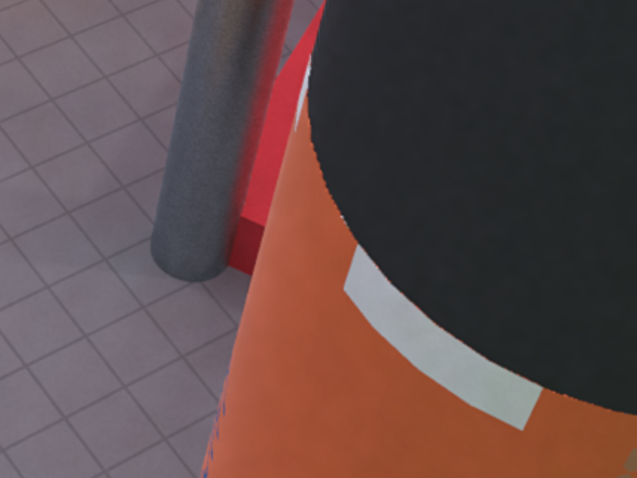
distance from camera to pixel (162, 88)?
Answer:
16.5 inches
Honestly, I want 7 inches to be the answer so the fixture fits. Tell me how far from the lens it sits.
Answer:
16.5 inches
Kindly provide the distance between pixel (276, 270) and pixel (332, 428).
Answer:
0.8 inches
